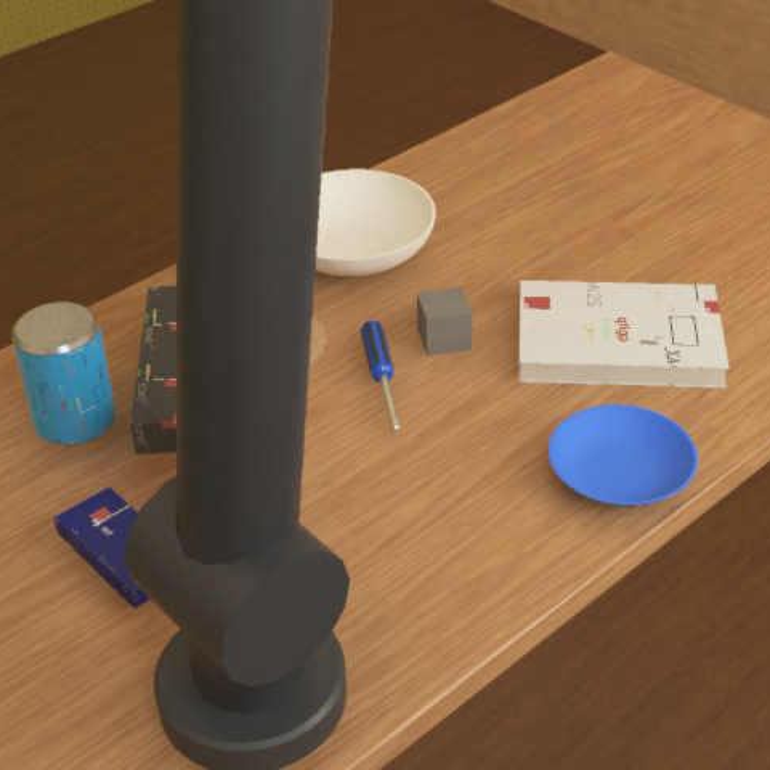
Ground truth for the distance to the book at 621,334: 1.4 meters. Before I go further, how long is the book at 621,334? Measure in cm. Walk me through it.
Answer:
Depth ≈ 140.0 cm (as stated)
Edges: (520, 331), (723, 336)
Size in the image = √((723 − 520)² + (336 − 331)²) = 203 px
Focal length ≈ 1440 px
True size = depth × size in the image ÷ focal length = 140.0 × 203 ÷ 1440 = 19.7 cm
